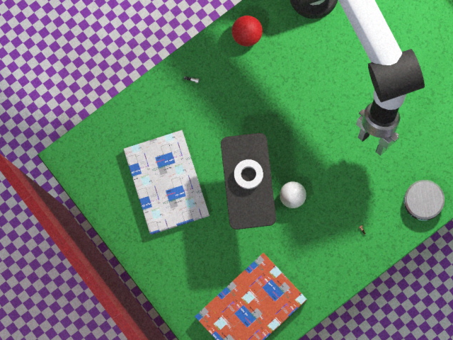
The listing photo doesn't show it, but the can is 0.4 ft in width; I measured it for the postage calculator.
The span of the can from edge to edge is 0.4 ft.
